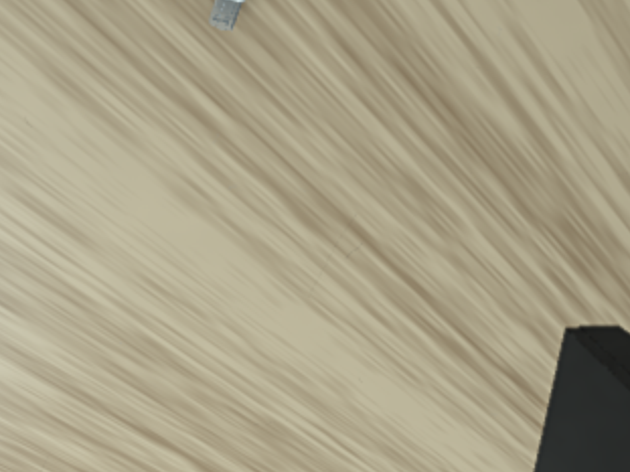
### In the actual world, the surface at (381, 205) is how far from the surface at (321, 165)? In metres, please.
0.049 m

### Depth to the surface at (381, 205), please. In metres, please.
0.427 m

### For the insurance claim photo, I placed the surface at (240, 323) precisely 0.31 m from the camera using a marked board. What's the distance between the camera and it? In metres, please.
0.31 m

